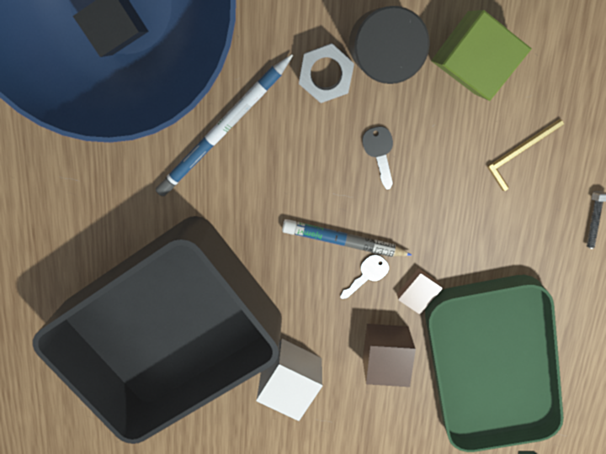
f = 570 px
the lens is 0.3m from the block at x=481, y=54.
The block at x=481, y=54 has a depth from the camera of 0.3m.
